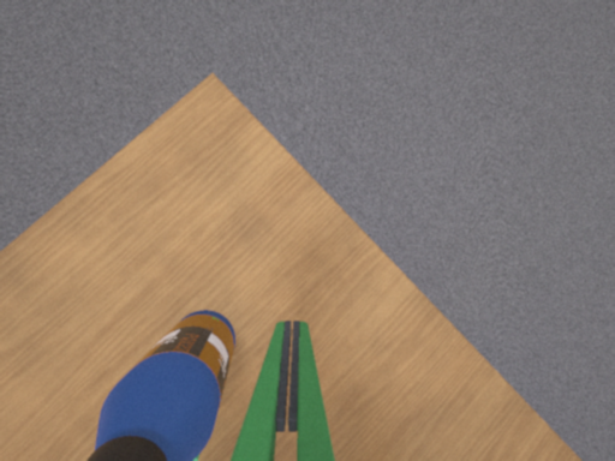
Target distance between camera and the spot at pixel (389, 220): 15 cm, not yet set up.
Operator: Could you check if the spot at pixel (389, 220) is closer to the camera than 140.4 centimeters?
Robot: Yes.
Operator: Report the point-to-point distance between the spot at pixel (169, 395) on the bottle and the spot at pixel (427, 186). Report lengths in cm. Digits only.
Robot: 128.7
